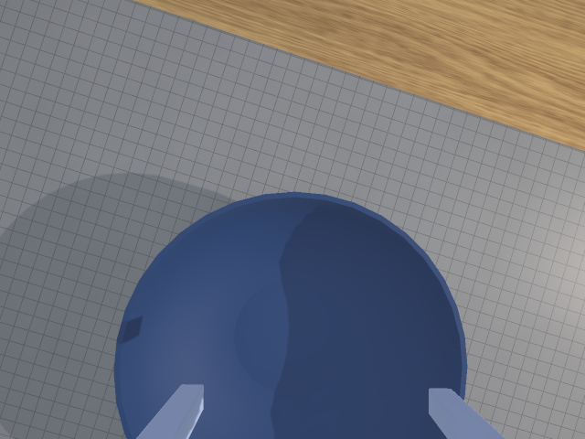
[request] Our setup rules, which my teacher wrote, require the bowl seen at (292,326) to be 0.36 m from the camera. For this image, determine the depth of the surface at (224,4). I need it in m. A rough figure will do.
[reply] The surface at (224,4) has a depth from the camera of 1.03 m.
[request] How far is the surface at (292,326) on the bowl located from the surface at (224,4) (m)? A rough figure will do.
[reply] A straight line from the surface at (292,326) on the bowl to the surface at (224,4) would be 1.06 m long.
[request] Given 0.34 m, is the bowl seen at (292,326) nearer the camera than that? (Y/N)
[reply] Y
